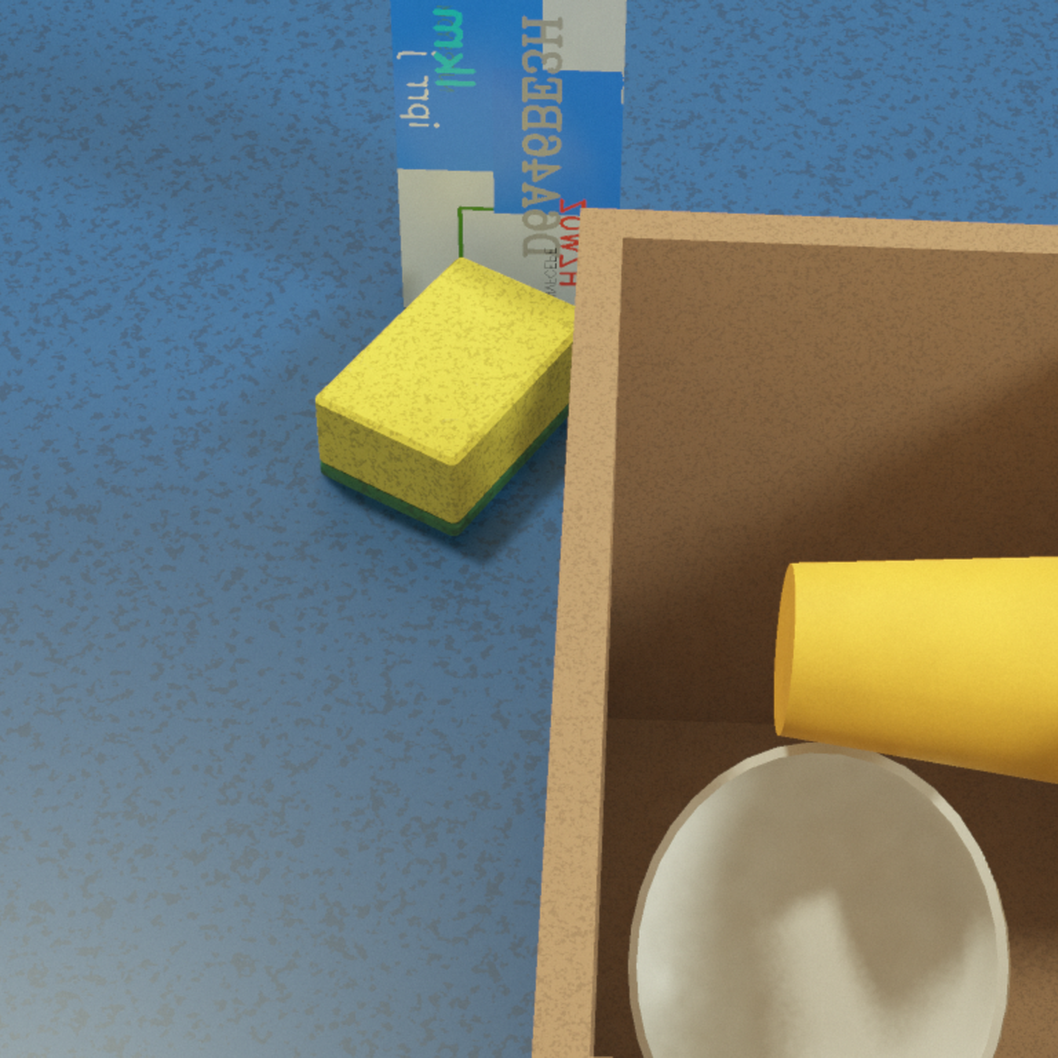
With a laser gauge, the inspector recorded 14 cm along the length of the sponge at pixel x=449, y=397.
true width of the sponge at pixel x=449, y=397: 9.7 cm
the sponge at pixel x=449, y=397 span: 14 cm
